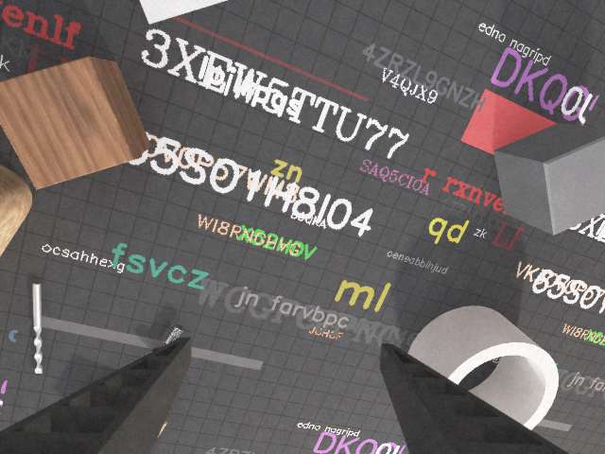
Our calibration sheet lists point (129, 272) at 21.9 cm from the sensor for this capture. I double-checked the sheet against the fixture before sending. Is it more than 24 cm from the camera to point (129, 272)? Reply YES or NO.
NO
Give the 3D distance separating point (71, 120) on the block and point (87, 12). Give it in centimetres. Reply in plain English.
I get 5.9 cm.
